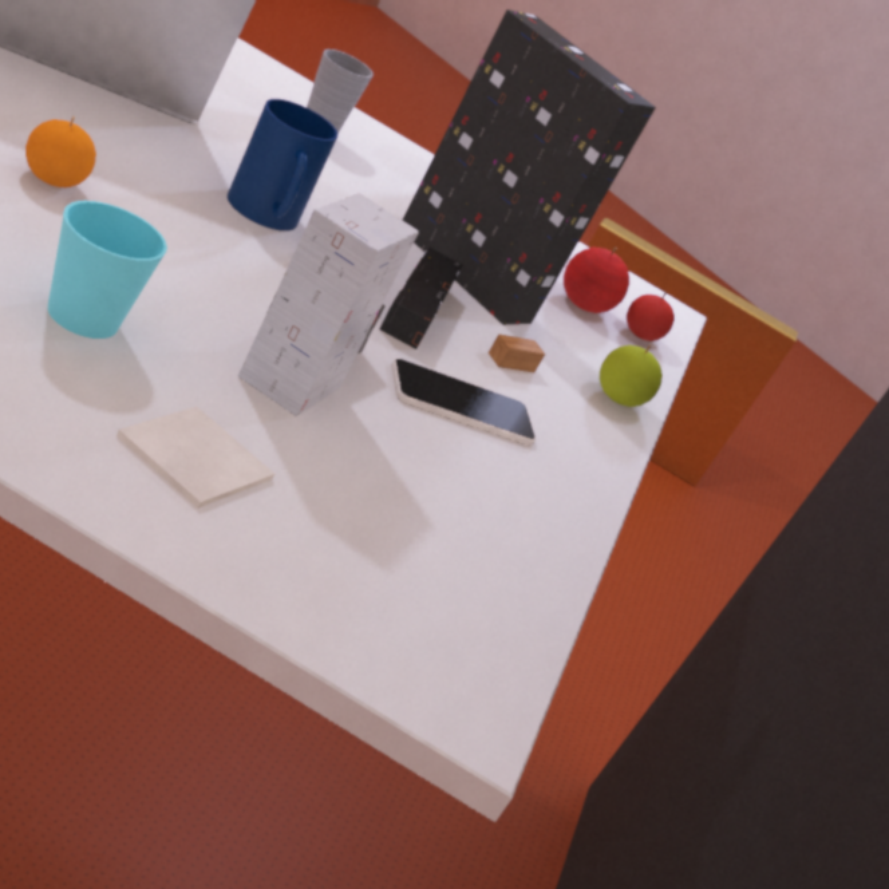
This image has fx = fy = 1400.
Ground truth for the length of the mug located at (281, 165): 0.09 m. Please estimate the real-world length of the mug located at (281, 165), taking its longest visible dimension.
0.09 m
